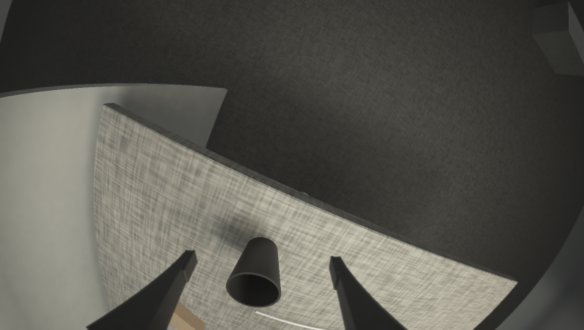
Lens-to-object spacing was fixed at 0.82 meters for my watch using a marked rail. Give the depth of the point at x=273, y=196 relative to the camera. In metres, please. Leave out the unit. 0.289
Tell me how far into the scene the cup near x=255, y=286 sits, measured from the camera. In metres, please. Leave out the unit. 0.274
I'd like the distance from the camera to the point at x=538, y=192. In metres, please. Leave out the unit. 1.208
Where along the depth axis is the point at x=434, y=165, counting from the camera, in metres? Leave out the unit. 1.159
